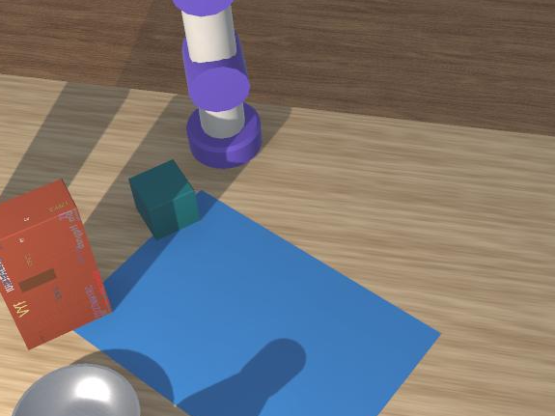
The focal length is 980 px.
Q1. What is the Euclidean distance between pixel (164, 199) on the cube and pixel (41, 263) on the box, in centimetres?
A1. 16.8 cm

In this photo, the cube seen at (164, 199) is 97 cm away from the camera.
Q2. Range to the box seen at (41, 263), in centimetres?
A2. 85.1 cm

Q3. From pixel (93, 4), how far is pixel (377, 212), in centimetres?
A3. 147.5 cm

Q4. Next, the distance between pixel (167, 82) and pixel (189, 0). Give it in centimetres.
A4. 125.1 cm

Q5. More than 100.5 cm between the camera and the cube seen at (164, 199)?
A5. no

